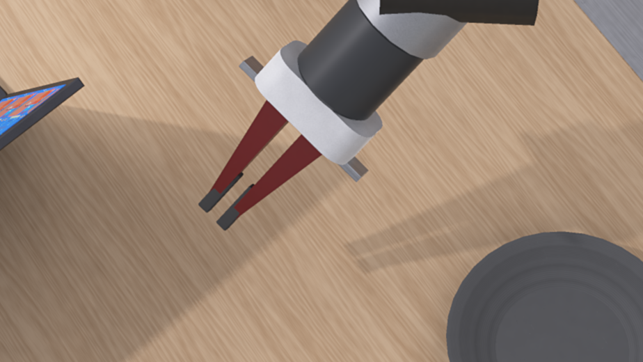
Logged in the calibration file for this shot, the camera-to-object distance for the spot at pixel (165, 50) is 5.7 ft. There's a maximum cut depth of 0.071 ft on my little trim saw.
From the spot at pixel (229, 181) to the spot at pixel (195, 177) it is 0.5 ft.
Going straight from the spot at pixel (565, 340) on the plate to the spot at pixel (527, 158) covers 0.5 ft.
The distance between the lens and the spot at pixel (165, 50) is 5.7 ft.
